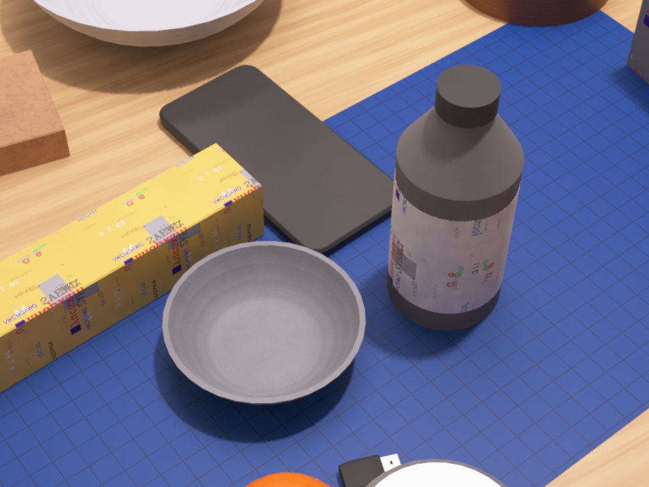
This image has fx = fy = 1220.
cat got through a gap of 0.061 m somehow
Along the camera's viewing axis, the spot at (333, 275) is 0.651 m out.
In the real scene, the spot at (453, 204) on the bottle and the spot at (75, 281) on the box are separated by 0.198 m, point to point.
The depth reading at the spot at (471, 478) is 0.473 m.
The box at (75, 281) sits 0.623 m from the camera.
